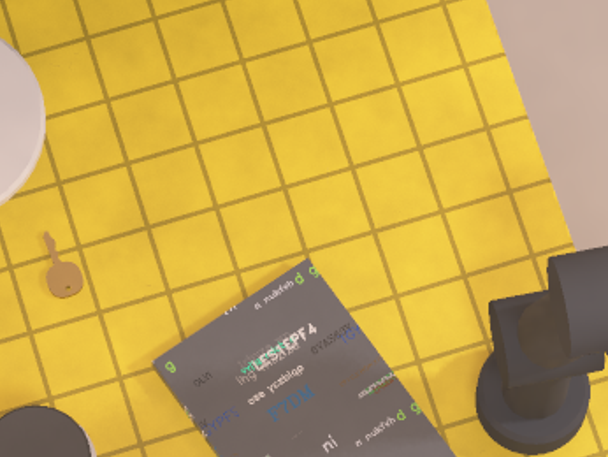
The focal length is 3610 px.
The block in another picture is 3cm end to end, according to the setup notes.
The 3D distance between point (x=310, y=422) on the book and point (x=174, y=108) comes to 26cm.
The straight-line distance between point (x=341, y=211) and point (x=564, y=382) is 24cm.
